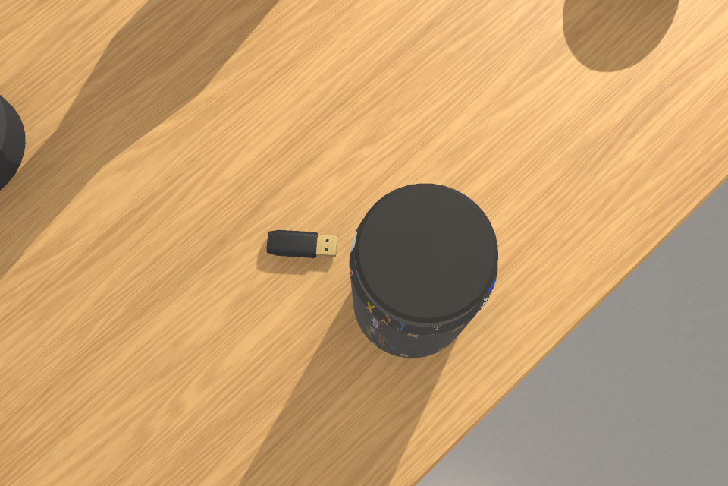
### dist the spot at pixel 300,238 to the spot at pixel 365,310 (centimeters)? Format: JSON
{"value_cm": 11.3}

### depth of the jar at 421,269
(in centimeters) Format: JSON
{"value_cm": 34.4}

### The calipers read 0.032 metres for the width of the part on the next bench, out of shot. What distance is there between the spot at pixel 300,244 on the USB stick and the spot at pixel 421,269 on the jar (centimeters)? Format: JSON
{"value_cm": 14.3}

